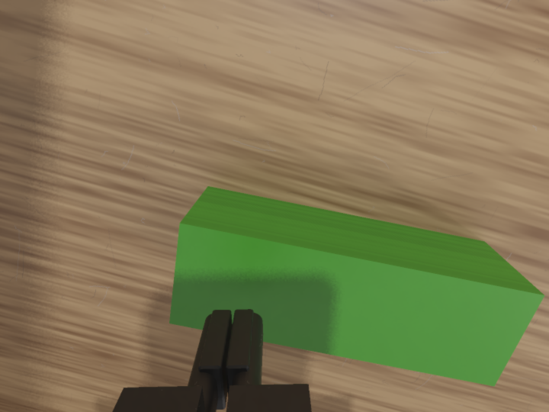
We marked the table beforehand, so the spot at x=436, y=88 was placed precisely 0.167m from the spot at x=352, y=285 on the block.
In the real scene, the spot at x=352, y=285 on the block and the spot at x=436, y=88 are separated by 0.167m, point to point.
